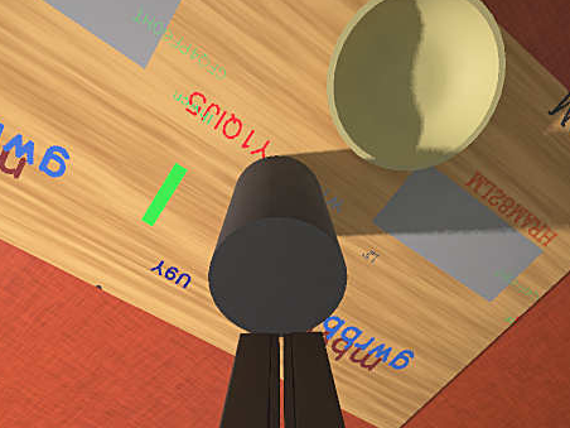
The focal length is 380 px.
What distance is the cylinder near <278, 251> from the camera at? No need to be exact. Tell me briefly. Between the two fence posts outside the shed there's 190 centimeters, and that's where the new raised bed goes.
Around 13 centimeters.
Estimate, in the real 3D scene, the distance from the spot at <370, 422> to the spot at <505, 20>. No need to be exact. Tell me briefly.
Estimated: 27 centimeters.
